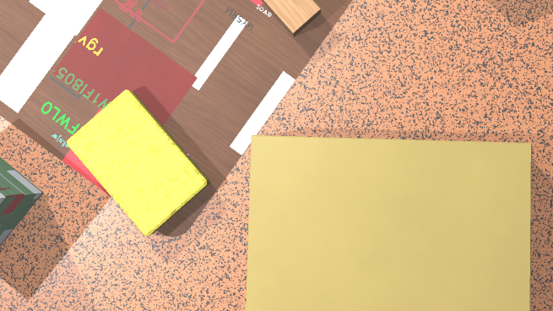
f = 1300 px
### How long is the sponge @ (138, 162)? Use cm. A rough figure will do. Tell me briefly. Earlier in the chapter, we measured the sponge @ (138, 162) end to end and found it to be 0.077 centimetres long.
About 10 centimetres, going by the photo. Is 0.077 centimetres a typo?

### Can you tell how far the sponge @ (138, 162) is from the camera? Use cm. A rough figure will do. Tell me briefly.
Roughly 108 centimetres.

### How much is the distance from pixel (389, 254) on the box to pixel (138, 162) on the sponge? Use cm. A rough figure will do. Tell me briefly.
approx 22 centimetres

